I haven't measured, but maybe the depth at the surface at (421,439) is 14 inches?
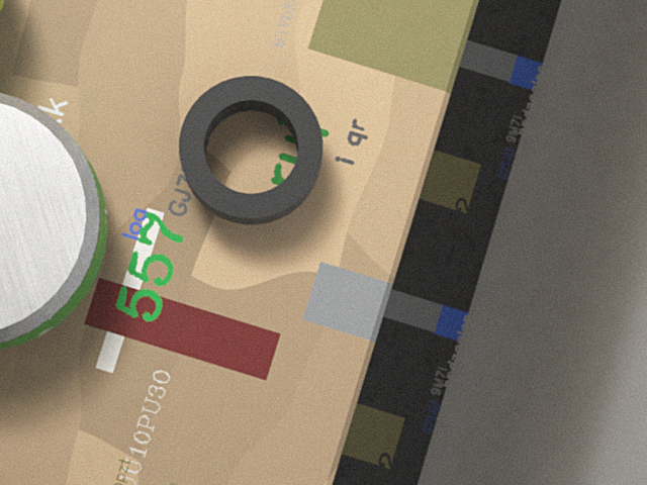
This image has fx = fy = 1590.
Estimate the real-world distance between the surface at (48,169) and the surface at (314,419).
Approx. 4.9 inches.
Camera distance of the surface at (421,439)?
Approx. 56.6 inches.
